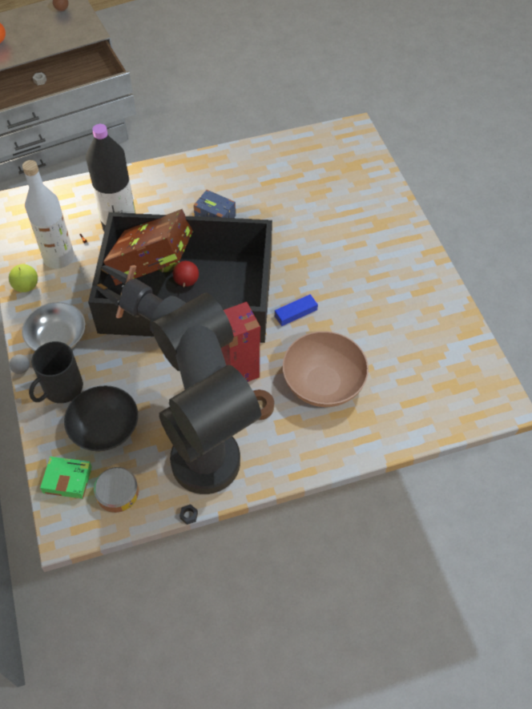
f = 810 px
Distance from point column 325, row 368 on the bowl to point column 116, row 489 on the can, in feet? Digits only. 1.7
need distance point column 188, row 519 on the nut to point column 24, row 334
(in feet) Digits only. 1.9
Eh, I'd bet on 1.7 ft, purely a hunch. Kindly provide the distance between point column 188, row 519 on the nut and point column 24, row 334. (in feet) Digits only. 1.9
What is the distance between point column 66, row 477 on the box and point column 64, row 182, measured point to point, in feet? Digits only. 2.8
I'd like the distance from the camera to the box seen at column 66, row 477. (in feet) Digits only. 5.3
